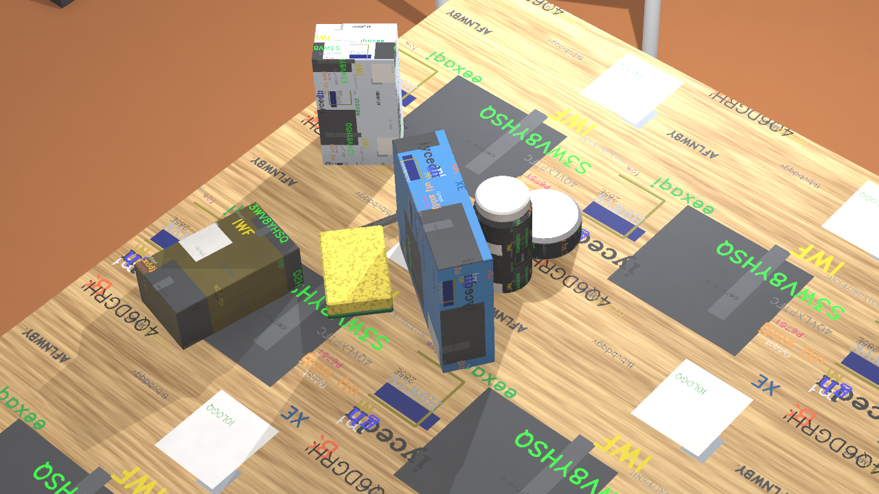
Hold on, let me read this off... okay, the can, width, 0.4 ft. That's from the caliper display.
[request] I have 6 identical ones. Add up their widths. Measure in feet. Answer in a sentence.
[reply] That comes to 2.4 ft.
